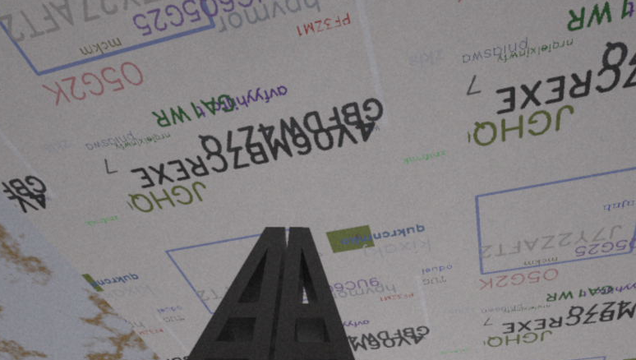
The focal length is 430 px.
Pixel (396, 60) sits 11 centimetres from the camera.
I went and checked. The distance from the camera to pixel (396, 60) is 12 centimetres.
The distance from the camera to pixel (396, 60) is 12 centimetres.
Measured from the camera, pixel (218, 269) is 18 centimetres away.
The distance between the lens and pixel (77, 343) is 22 centimetres.
